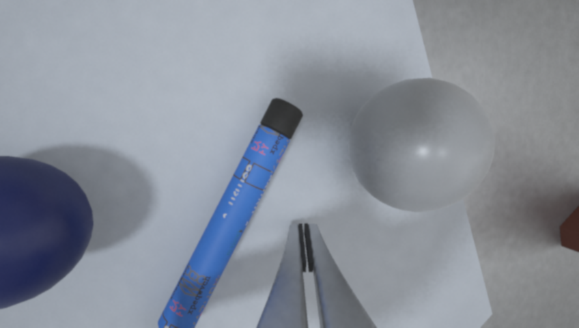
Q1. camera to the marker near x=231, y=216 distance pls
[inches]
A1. 4.4 in

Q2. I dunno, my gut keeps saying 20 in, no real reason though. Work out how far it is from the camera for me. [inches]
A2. 4.4 in

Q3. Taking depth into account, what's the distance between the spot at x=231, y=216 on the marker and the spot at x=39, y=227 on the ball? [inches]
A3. 2.3 in

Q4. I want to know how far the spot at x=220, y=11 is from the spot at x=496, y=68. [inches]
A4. 69.9 in

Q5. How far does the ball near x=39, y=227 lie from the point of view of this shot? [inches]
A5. 2.7 in

